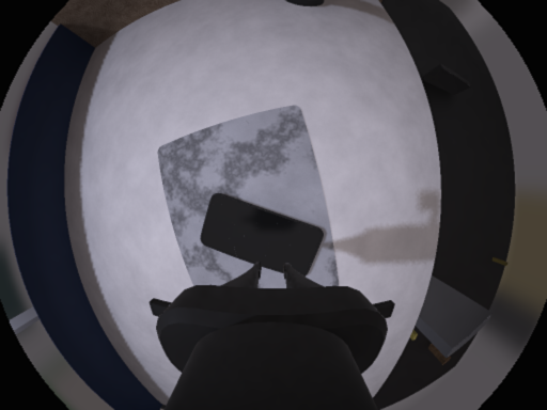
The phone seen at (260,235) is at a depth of 0.223 metres.
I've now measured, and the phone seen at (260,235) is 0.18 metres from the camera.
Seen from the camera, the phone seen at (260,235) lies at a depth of 0.18 metres.
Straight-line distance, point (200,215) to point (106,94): 0.292 metres.
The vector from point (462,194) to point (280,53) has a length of 1.63 metres.
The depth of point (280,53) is 0.168 metres.
